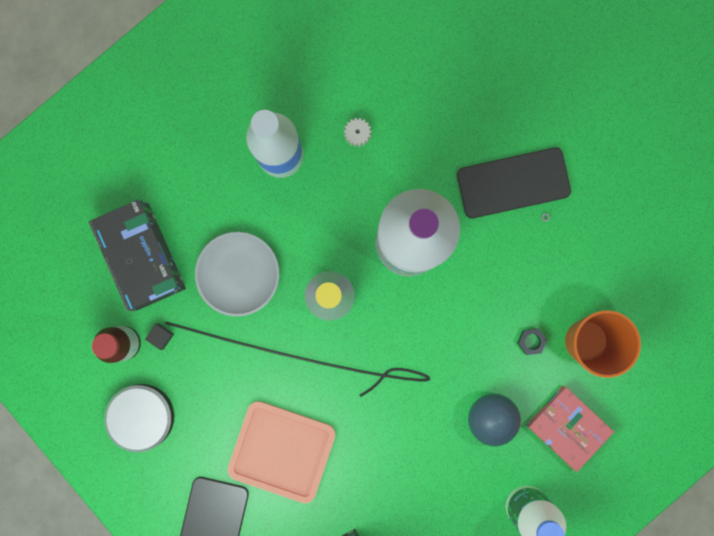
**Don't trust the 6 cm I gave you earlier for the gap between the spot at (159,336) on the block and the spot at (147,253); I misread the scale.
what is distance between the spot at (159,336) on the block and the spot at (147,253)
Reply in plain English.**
I get 11 cm.

